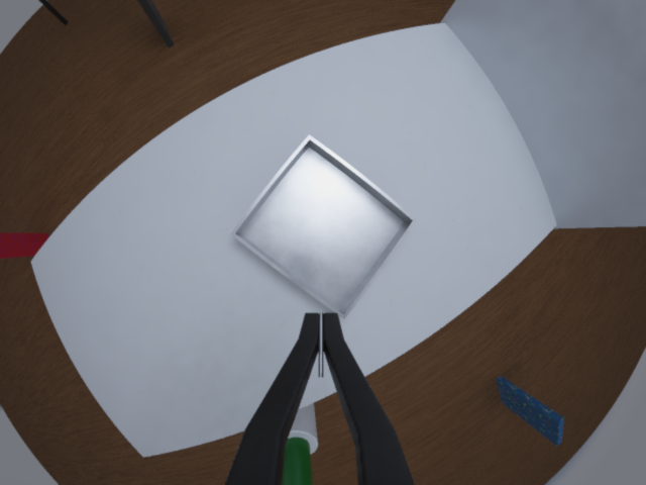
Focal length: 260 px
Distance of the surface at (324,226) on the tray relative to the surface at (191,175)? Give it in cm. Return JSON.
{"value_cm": 26.3}
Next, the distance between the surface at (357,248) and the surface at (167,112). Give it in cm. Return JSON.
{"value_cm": 128.2}
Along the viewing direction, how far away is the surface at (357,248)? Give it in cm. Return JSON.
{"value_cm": 44.9}
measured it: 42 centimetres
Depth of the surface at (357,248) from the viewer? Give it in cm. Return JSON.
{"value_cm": 42}
